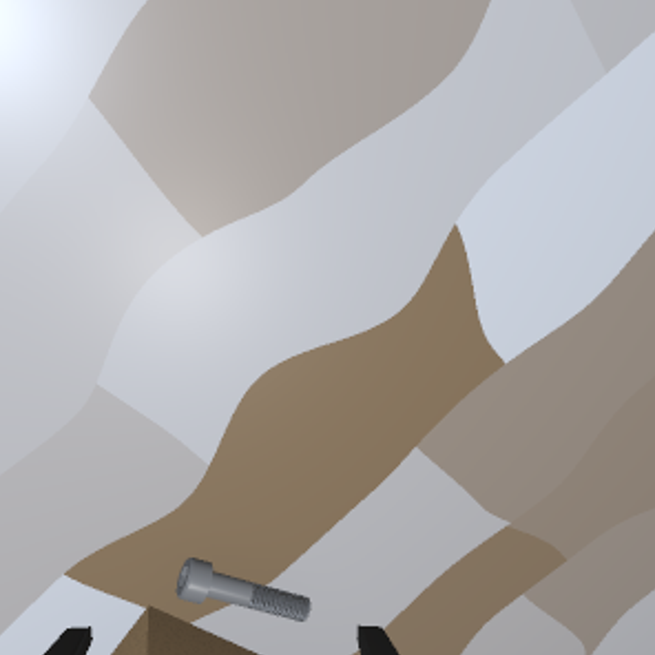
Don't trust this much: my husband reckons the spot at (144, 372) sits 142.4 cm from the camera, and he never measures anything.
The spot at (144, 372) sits 14 cm from the camera.
